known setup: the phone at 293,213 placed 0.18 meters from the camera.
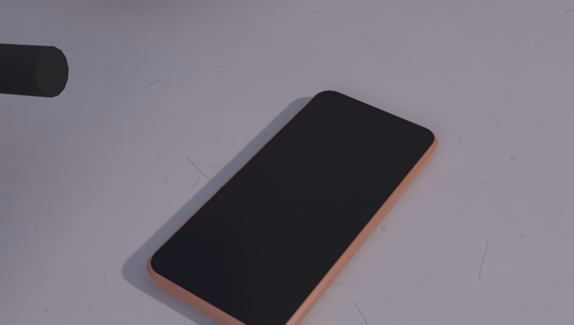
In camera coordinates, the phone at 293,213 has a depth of 0.18 meters.
